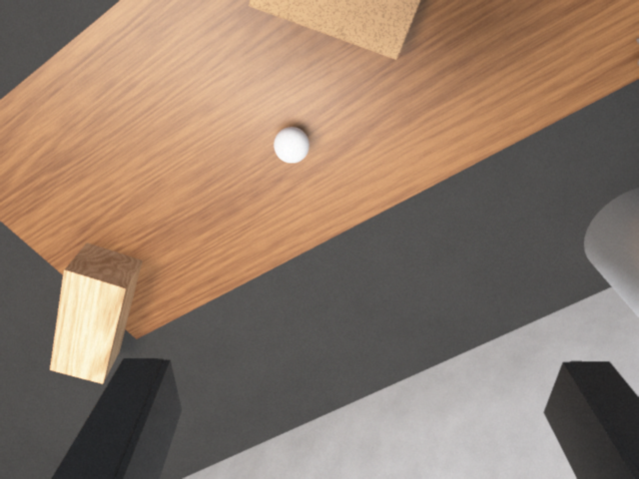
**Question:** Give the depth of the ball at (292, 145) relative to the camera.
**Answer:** 307mm

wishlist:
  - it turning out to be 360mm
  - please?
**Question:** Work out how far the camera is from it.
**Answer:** 307mm

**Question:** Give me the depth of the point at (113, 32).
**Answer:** 293mm

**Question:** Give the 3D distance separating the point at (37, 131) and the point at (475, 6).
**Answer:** 315mm

